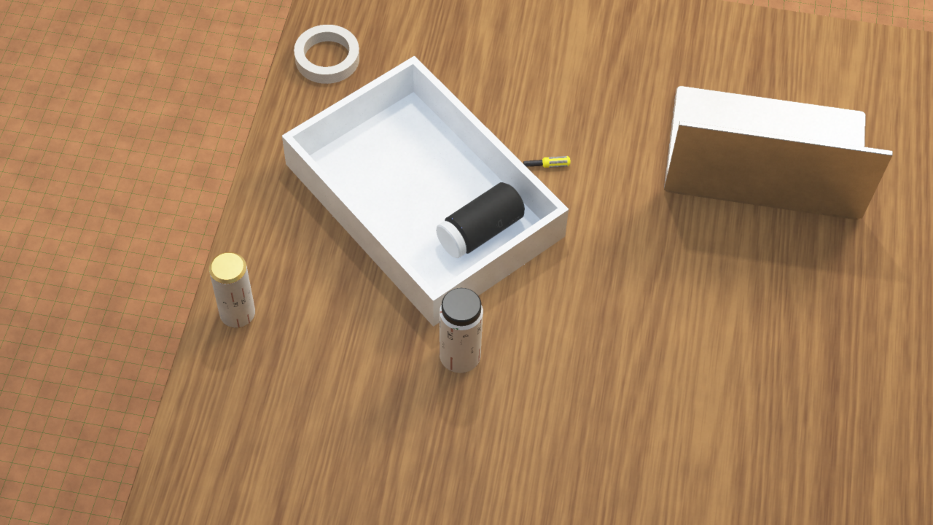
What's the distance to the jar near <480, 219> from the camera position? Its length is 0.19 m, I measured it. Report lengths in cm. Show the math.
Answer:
Physical size = 19.0 cm (as stated)
Edge pixels: (442, 245), (518, 194)
Size in pixels = √((518 − 442)² + (245 − 194)²) = 92 px
Focal length ≈ 1540 px
Distance from the camera = focal length × physical size ÷ size in pixels = 1540 × 19.0 ÷ 92 = 318.0 cm
